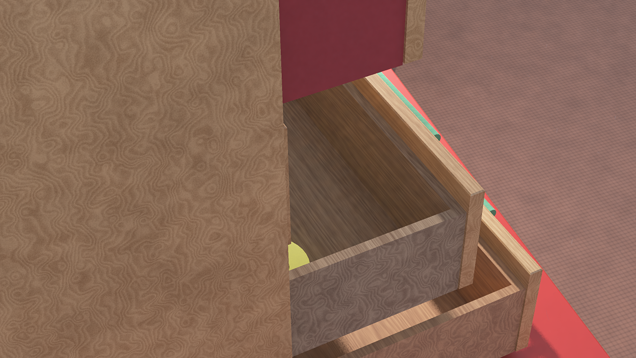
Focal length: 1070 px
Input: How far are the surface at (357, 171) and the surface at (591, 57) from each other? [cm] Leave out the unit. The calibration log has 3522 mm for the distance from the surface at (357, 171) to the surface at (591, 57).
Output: 352.2
